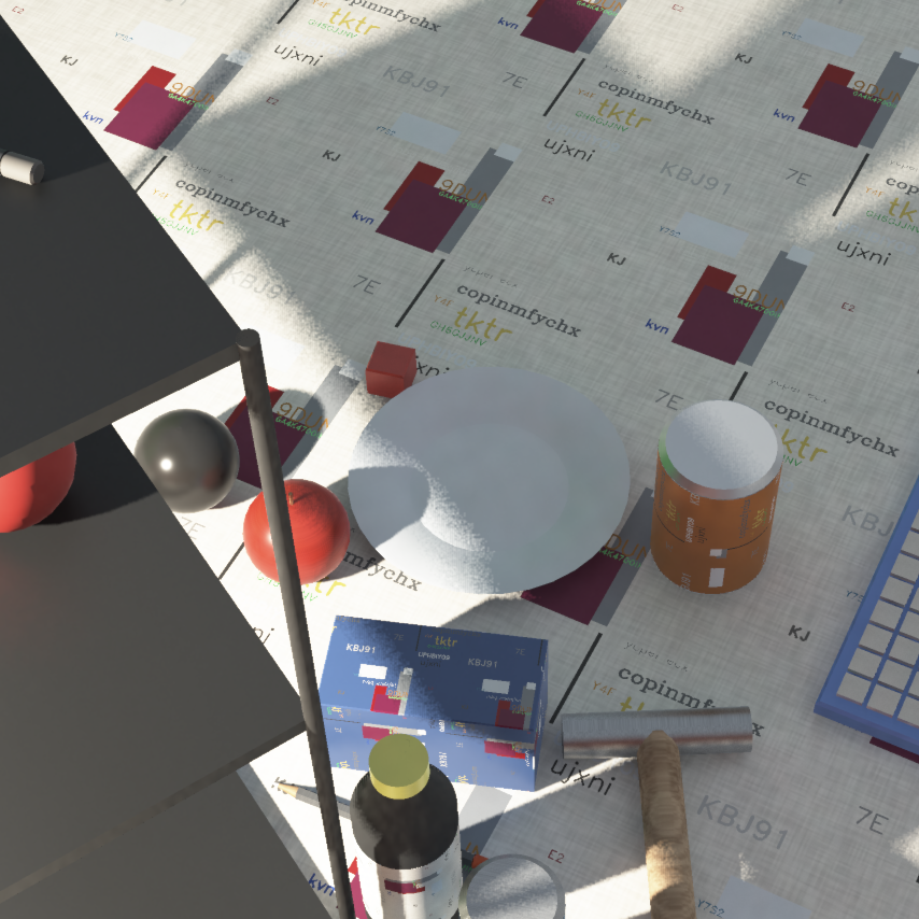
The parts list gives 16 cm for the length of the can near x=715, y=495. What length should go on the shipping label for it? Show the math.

Actual span = 16.0 cm (your figure)
There's nothing to calculate: the length is 16.0 cm.
